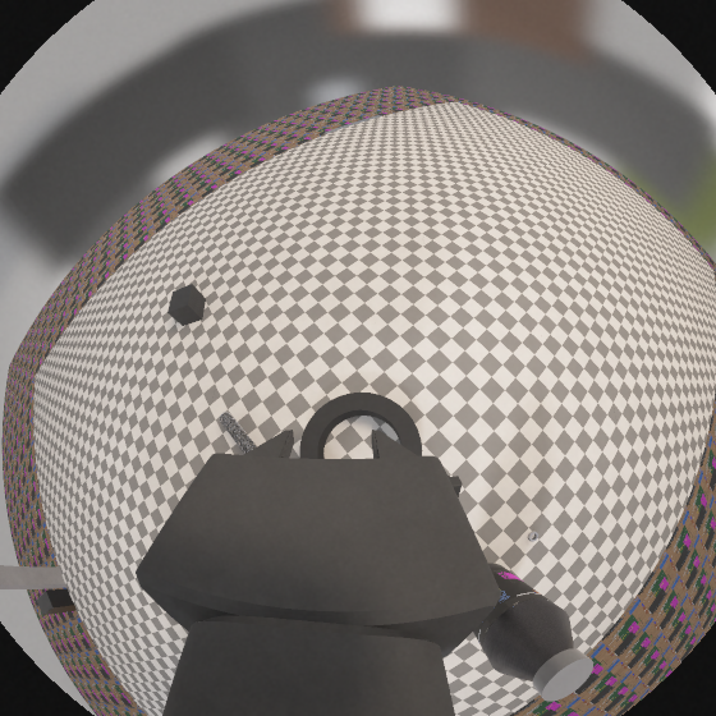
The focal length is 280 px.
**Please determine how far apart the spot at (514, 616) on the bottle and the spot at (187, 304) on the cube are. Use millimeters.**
453 millimetres.

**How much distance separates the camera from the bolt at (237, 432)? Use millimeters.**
259 millimetres.

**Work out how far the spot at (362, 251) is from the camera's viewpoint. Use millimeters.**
363 millimetres.

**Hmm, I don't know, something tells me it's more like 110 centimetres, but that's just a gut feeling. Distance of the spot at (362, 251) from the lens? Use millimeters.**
363 millimetres.

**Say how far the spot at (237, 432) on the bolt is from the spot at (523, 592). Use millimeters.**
290 millimetres.

